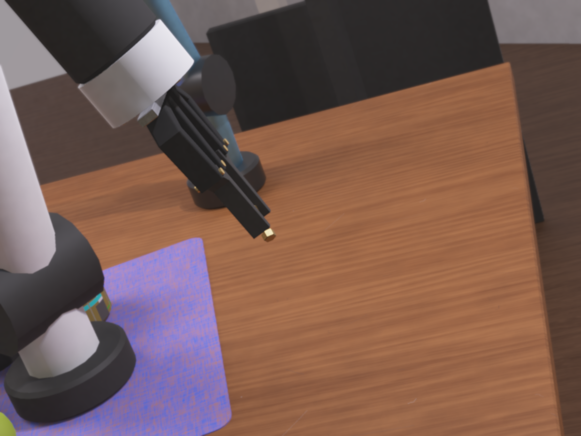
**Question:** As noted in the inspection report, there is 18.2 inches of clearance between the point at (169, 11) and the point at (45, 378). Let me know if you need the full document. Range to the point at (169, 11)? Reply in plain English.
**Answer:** It's 51 inches away.

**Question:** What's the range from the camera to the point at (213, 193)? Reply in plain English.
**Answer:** Depth: 54.2 inches.

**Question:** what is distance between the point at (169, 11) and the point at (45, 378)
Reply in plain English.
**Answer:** You said it's 18.2 inches.

